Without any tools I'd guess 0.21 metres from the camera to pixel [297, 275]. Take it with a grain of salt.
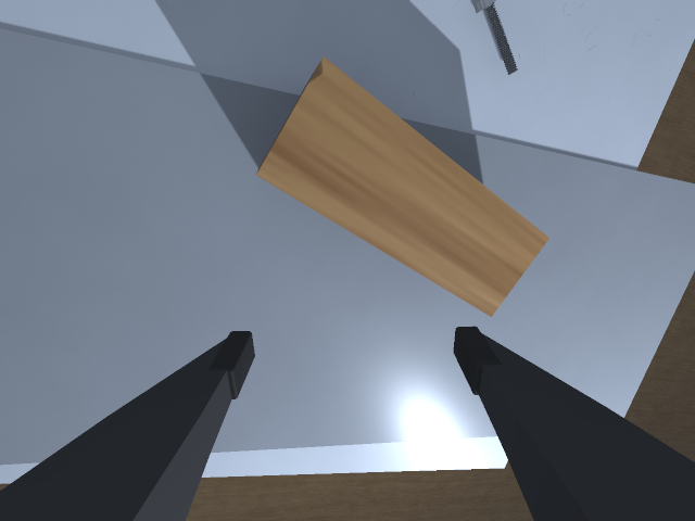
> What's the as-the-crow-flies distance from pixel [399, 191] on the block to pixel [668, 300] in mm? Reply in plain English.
The straight-line distance between pixel [399, 191] on the block and pixel [668, 300] is 265 millimetres.
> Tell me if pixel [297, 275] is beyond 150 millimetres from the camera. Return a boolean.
True
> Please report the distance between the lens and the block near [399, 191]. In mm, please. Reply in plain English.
The block near [399, 191] has a depth from the camera of 133 millimetres.
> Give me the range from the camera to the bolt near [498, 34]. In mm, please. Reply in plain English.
Measured from the camera, the bolt near [498, 34] is 163 millimetres away.
